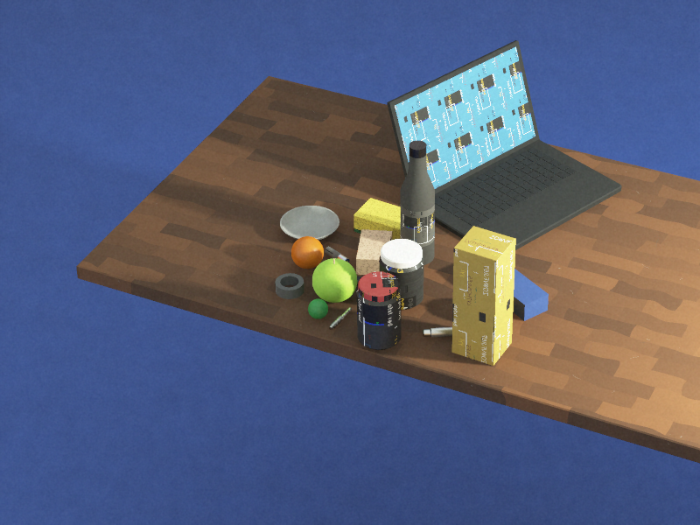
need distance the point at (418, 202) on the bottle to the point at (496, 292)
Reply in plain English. A straight line from the point at (418, 202) on the bottle to the point at (496, 292) would be 1 ft long.
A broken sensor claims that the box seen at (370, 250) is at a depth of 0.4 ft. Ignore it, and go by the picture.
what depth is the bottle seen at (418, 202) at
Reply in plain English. The distance between the lens and the bottle seen at (418, 202) is 11.2 ft.
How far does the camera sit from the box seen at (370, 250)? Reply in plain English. The camera depth at the box seen at (370, 250) is 11.4 ft.
